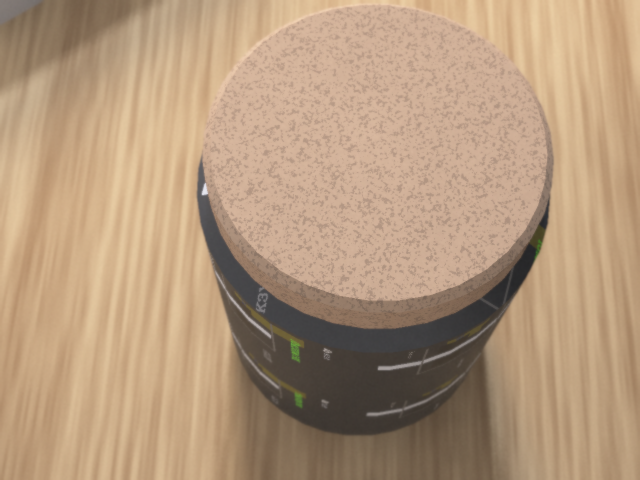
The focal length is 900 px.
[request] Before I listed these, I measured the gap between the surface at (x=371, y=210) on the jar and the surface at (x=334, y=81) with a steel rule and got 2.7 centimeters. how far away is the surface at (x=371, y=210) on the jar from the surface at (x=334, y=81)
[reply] 2.7 centimeters
